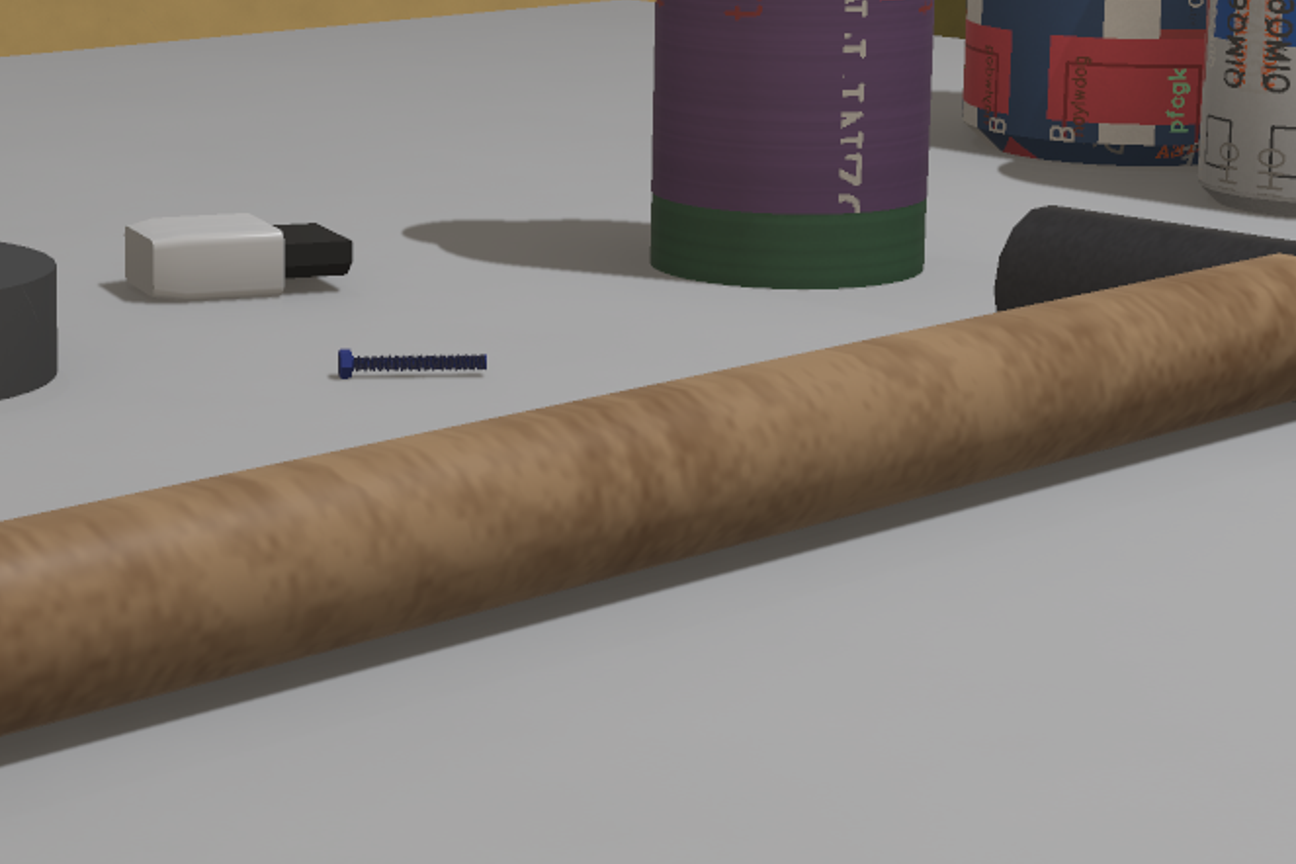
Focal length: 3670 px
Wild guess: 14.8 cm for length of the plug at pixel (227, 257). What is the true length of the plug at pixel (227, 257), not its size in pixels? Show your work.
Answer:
Depth ≈ 71.2 cm
Endpoints: (125, 262), (351, 250)
Span in the image = √((351 − 125)² + (262 − 250)²) = 226 px
True span = depth × span in the image ÷ focal length = 71.2 × 226 ÷ 3670 = 4.4 cm
